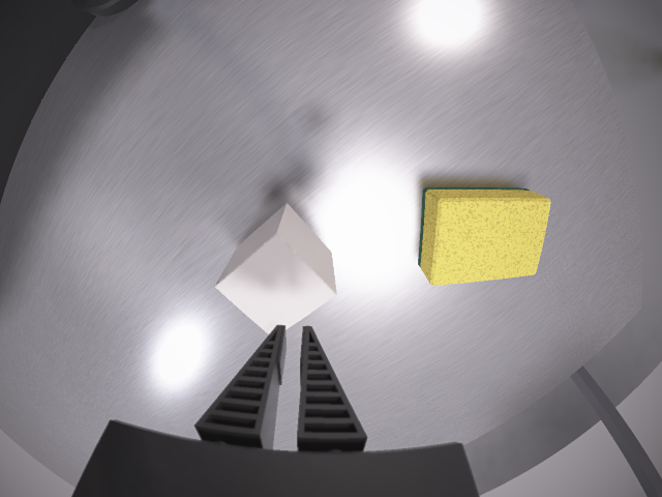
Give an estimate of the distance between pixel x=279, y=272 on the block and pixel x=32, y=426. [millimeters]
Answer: 866 millimeters.
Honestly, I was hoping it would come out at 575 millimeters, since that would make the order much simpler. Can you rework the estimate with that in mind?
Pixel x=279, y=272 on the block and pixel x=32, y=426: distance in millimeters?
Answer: 866 millimeters.
